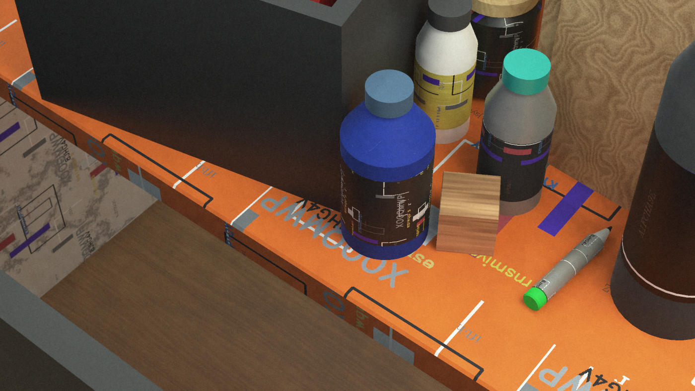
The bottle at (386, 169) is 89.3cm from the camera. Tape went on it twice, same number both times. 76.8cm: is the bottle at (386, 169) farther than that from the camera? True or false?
true
